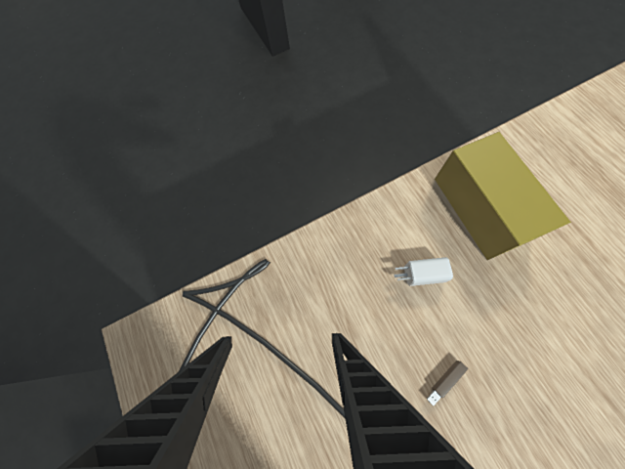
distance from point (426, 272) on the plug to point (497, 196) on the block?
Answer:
~0.109 meters
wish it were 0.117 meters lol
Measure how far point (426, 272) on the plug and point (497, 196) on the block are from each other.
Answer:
~0.109 meters
